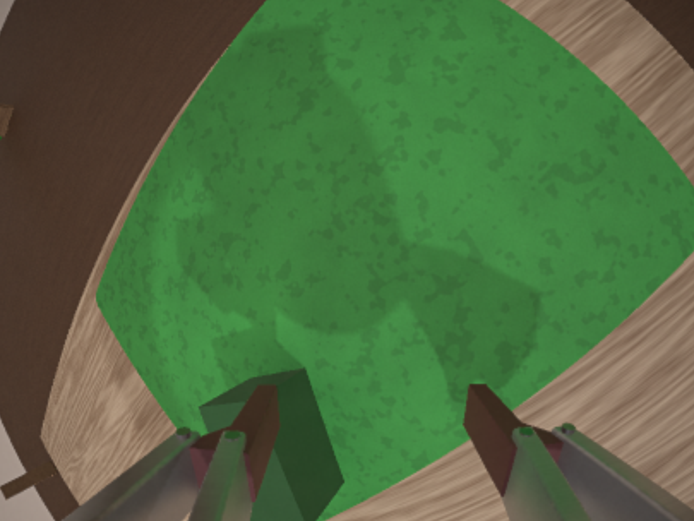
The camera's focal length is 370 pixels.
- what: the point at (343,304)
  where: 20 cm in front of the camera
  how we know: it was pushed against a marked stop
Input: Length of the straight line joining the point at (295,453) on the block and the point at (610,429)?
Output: 17.2 cm.
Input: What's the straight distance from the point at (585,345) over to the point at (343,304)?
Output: 12.9 cm.
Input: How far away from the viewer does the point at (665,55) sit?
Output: 12.3 cm.
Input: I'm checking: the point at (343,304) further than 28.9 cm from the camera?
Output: No.
